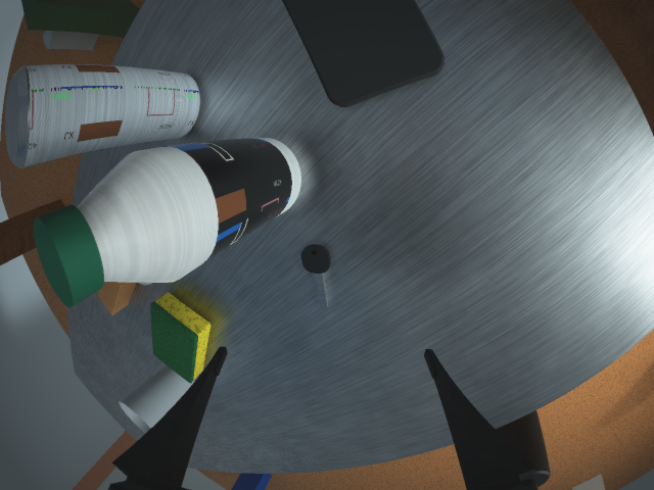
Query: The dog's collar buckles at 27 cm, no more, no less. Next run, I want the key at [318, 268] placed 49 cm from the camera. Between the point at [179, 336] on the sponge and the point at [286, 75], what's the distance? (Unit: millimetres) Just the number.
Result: 247
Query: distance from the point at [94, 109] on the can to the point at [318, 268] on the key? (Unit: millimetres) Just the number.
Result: 171
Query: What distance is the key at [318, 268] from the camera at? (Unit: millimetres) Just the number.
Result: 192
